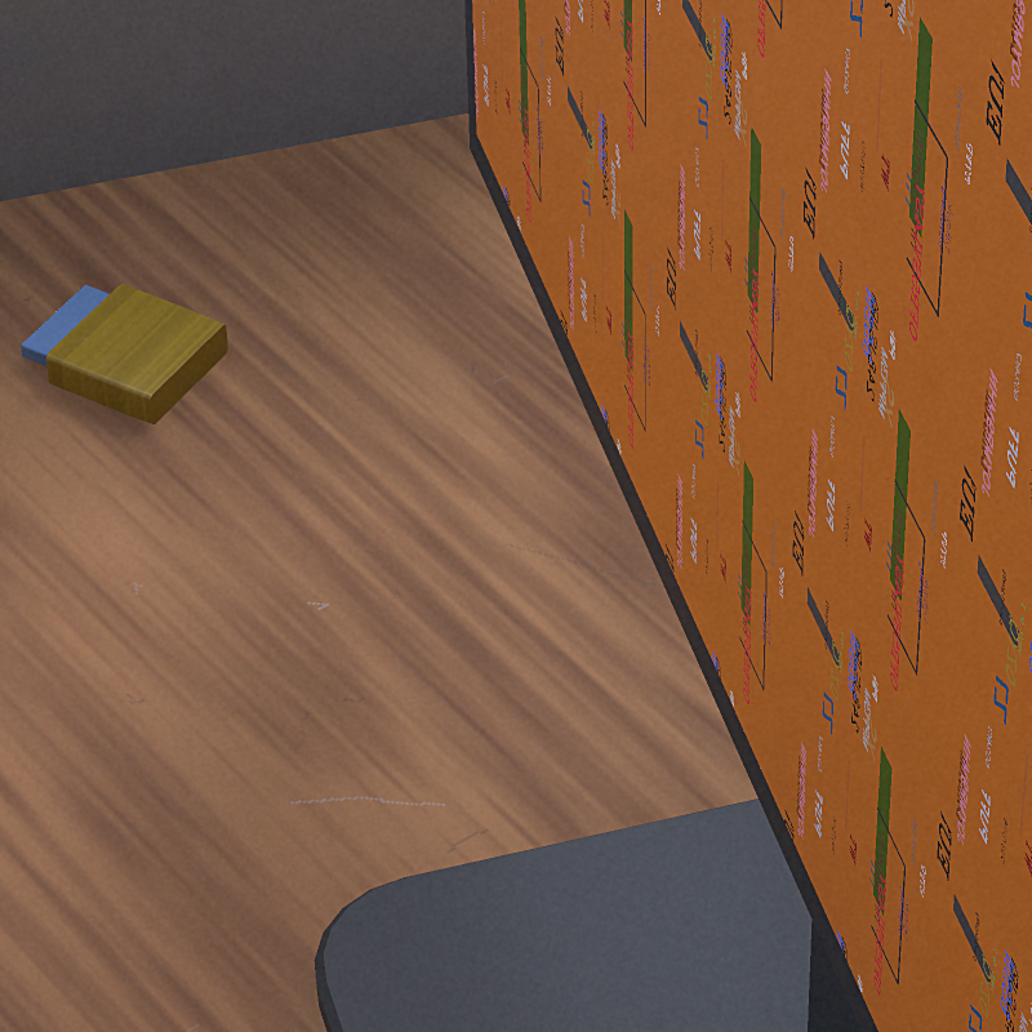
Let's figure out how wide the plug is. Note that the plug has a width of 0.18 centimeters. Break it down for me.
0.18 centimeters can't be right, so I'll go by the picture.
Distance ≈ 108.3 cm
Edges: (49, 318), (200, 379)
Size in pixels = √((200 - 49)² + (379 - 318)²) = 163 px
Focal length ≈ 4360 px
True size = distance × size in pixels / focal length = 108.3 × 163 / 4360 = 4.0 cm
